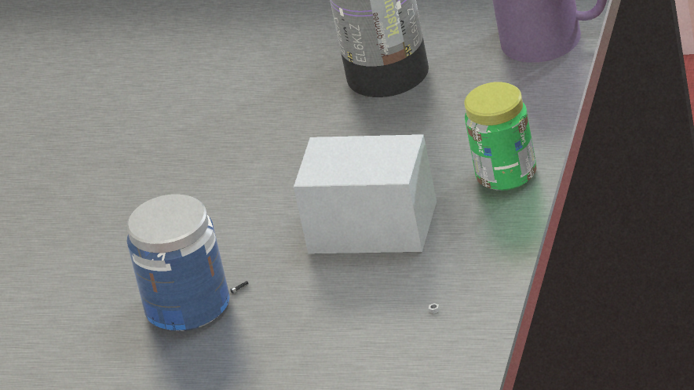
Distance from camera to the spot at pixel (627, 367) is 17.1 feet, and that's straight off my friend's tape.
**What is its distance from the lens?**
17.1 feet

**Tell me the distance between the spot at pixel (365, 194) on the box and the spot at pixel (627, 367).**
3.3 feet

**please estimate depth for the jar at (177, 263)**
13.8 feet

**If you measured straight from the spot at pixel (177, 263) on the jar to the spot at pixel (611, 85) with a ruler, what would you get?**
3 feet

